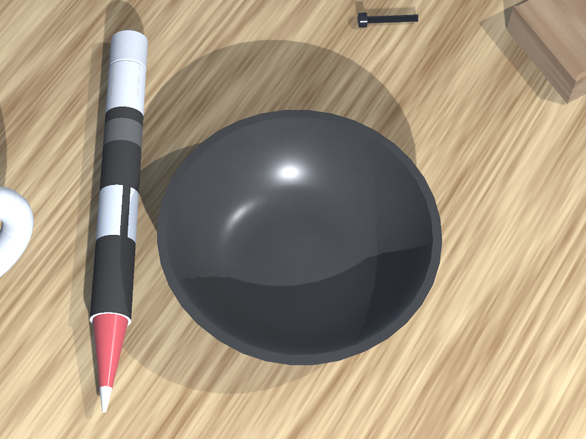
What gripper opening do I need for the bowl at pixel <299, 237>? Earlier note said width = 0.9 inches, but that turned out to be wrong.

3.6 inches

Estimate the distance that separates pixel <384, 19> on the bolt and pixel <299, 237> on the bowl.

3.9 inches

